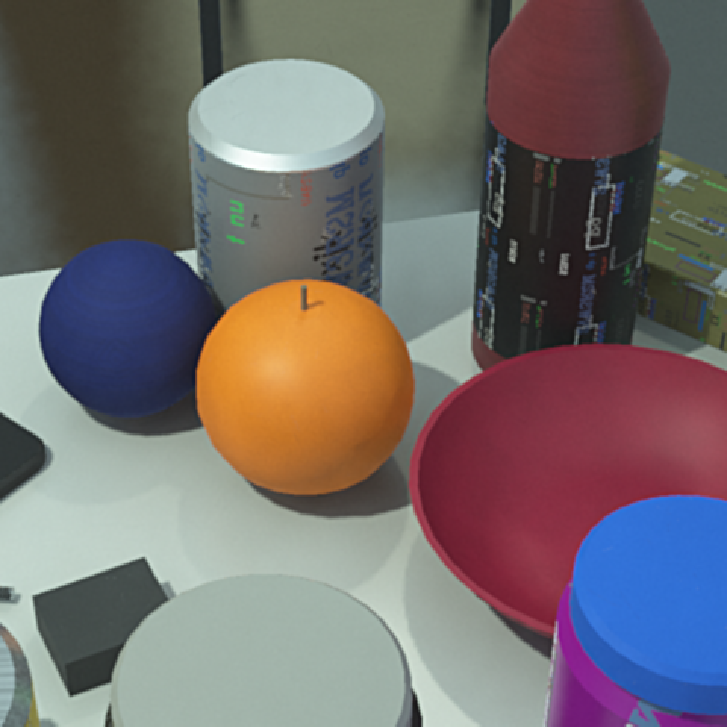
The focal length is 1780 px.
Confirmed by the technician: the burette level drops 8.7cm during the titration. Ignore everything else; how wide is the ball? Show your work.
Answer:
Distance from the camera ≈ 66.9 cm
Opposite edges: (43, 300), (201, 352)
Span in pixels = √((201 − 43)² + (352 − 300)²) = 166 px
Physical span = distance from the camera × span in pixels ÷ focal length = 66.9 × 166 ÷ 1780 = 6.2 cm
